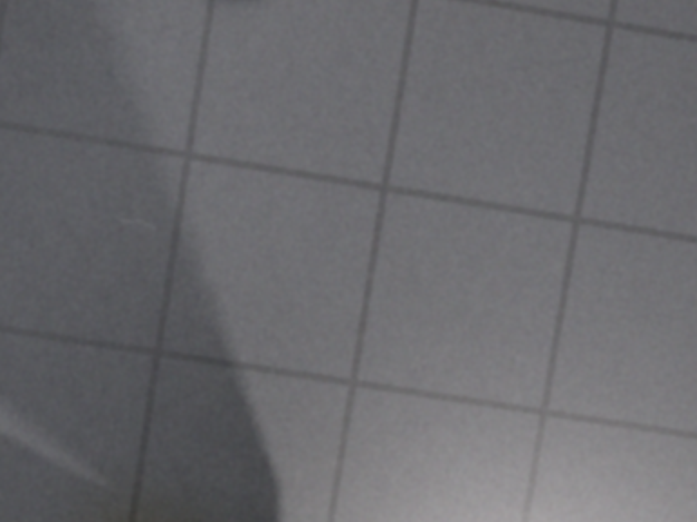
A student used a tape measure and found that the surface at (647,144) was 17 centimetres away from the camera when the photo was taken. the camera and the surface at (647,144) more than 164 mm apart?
Yes.
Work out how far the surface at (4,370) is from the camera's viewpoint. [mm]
158 mm.
